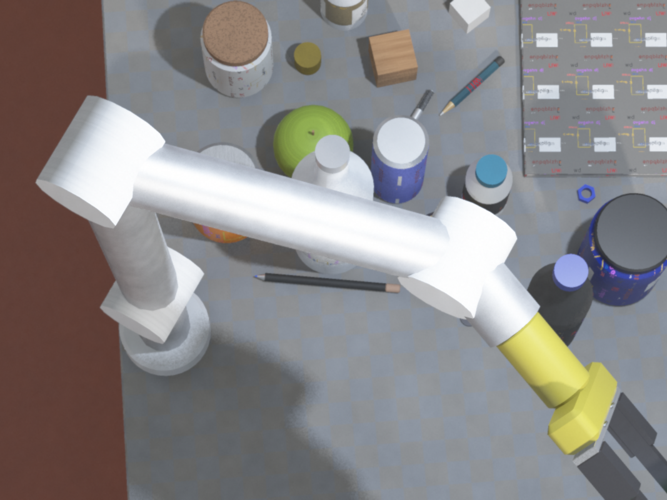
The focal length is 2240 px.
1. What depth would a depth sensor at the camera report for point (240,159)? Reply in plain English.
2.13m from the camera.
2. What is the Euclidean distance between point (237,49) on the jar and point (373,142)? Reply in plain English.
The distance is about 0.17m.
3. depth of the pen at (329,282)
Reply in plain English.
About 2.2m.
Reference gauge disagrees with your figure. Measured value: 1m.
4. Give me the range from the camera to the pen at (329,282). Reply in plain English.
The answer is 1m.
